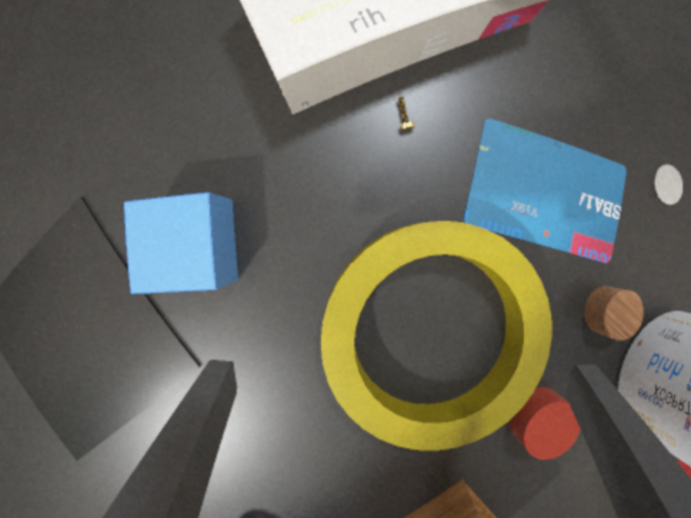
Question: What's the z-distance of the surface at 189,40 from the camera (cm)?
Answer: 20.2cm

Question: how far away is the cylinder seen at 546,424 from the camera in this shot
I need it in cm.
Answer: 19cm

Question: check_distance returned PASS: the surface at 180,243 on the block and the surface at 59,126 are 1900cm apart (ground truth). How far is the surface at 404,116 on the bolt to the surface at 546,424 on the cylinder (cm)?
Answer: 16.2cm

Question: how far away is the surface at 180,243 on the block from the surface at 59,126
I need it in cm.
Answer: That 1900cm doesn't fit this picture. I'd estimate 11.9cm.

